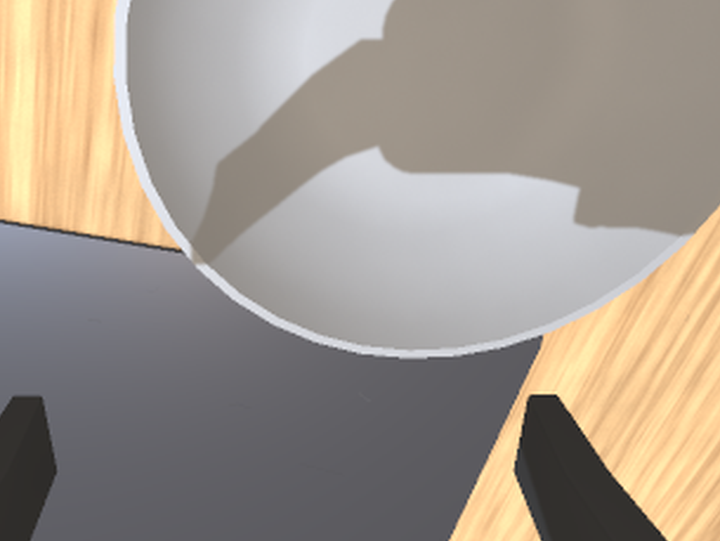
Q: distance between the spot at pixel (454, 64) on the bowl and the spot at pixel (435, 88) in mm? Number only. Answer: 8
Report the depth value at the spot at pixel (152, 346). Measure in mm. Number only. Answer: 264
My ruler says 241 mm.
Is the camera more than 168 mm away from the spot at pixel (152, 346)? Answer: yes
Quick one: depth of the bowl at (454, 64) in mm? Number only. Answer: 201
